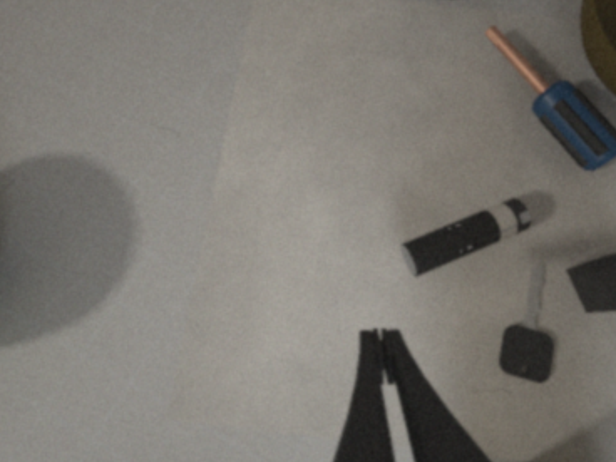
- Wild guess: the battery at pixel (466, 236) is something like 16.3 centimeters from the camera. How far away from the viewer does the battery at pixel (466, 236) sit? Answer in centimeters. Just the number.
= 18.5
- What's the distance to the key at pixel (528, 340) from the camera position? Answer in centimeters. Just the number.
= 18.6
